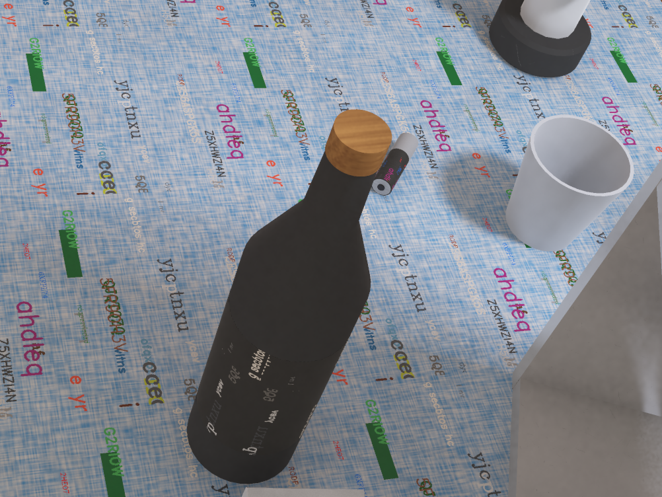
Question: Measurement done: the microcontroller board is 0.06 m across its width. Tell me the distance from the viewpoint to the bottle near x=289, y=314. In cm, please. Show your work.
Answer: Real span ≈ 7.4 cm
Edge pixels: (235, 275), (359, 316)
Span in pixels = √((359 − 235)² + (316 − 275)²) = 131 px
Focal length ≈ 1190 px
Distance from the camera = focal length × real span ÷ span in pixels = 1190 × 7.4 ÷ 131 = 67.2 cm
